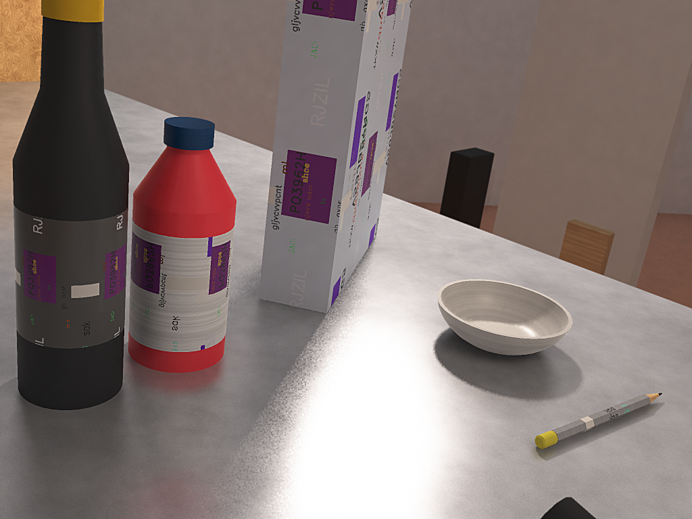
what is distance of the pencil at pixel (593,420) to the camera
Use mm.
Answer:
Around 512 mm.
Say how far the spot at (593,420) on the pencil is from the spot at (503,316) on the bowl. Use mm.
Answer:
Around 148 mm.
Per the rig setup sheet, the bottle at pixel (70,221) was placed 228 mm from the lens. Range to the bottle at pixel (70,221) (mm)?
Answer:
228 mm.
